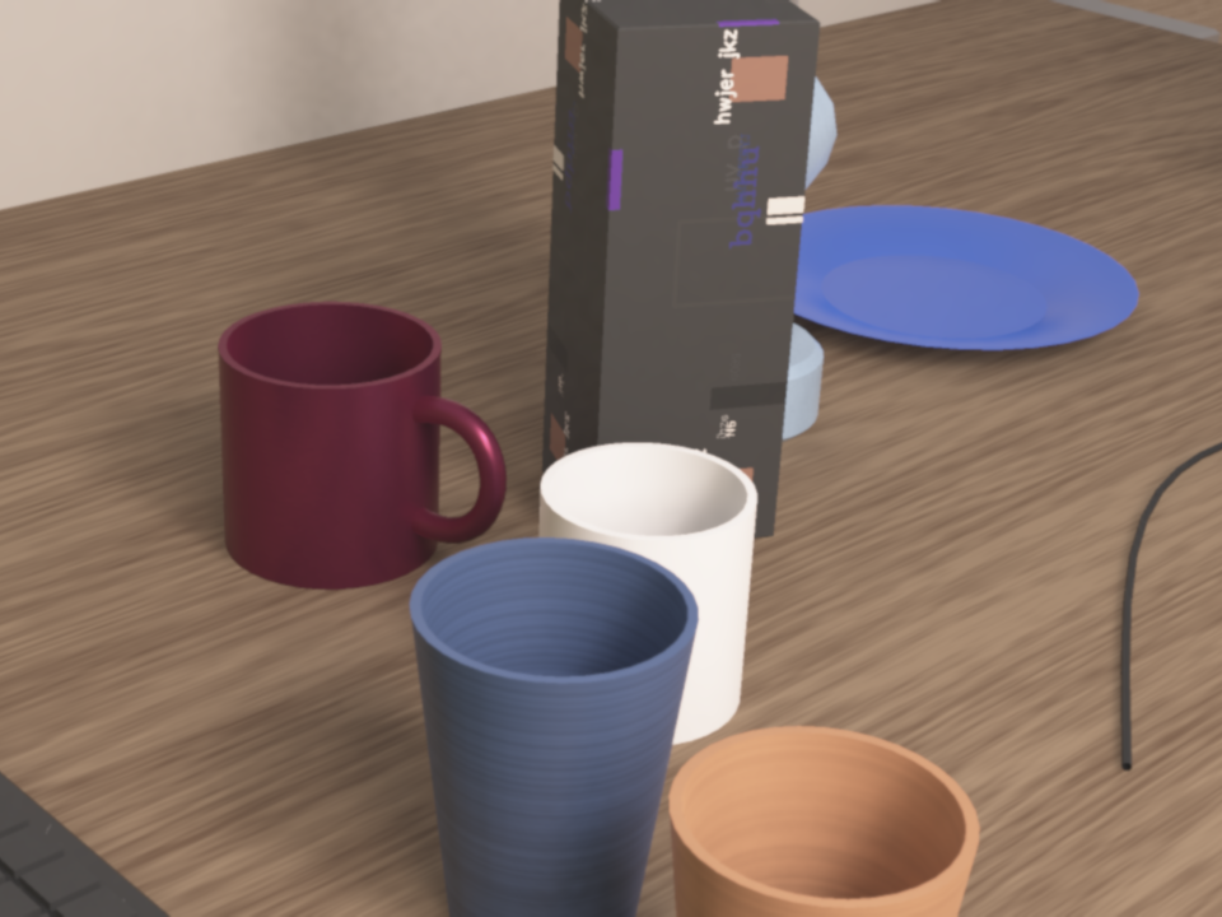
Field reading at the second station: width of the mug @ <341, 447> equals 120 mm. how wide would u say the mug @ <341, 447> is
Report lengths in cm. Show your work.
Actual span = 12.0 cm (as stated)
So the width is 12.0 cm.
